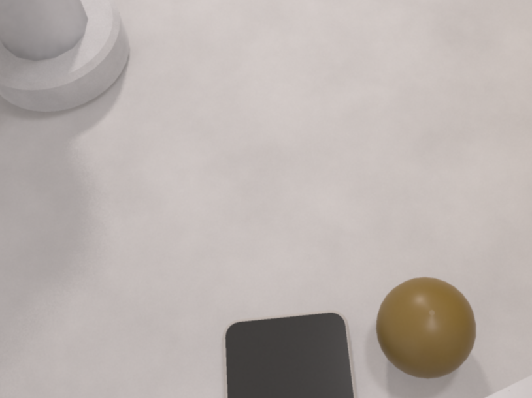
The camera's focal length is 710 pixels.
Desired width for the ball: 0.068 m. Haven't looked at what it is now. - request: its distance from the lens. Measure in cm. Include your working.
True size ≈ 5.5 cm
Edge pixels: (390, 291), (462, 363)
Size in the image = √((462 - 390)² + (363 - 291)²) = 102 px
Distance = focal length × true size / size in the image = 710 × 5.5 / 102 = 38.3 cm
